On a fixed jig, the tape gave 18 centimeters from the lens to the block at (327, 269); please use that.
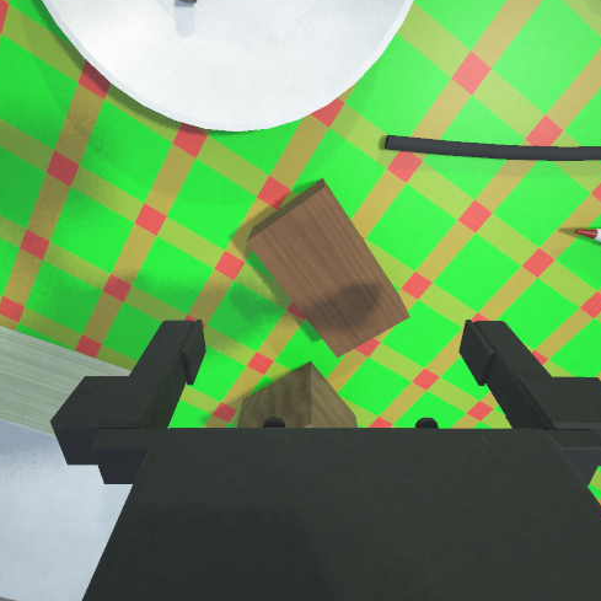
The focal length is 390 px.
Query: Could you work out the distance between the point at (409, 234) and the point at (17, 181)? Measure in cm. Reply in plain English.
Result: As the crow flies, the point at (409, 234) to the point at (17, 181) is 19 centimeters.
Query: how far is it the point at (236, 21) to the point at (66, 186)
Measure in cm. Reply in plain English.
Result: The direct distance between the point at (236, 21) and the point at (66, 186) works out to 11 centimeters.
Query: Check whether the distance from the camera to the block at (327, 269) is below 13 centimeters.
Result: no
